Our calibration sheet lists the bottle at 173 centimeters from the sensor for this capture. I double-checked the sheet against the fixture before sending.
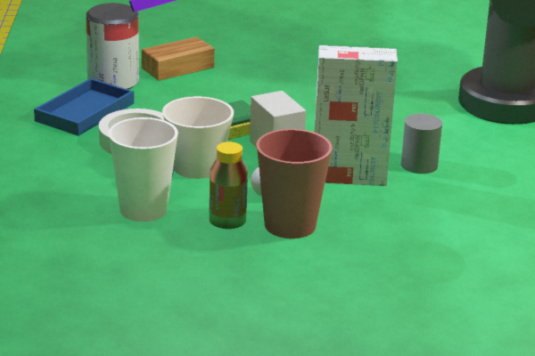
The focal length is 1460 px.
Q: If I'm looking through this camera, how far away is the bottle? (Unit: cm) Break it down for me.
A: Depth ≈ 173.0 cm (as stated)
So the depth is 173.0 cm.
